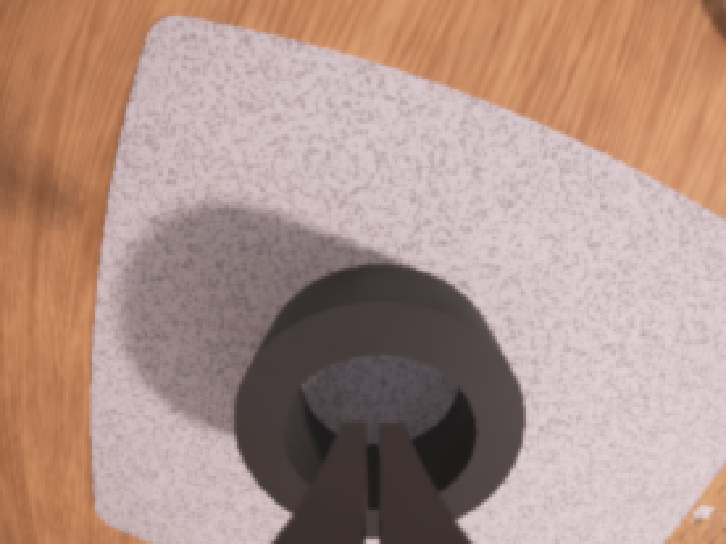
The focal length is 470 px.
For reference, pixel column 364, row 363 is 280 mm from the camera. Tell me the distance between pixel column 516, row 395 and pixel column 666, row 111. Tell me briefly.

As the crow flies, pixel column 516, row 395 to pixel column 666, row 111 is 192 mm.

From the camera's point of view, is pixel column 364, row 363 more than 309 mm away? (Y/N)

N.

